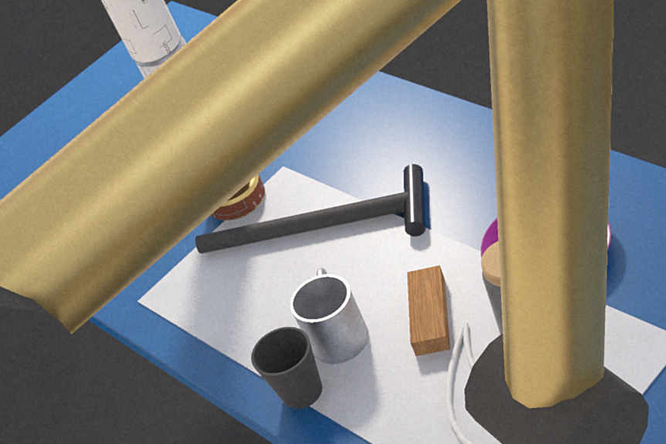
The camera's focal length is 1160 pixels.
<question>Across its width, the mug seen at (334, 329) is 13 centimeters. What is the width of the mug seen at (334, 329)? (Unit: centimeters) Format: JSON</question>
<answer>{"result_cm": 13}</answer>
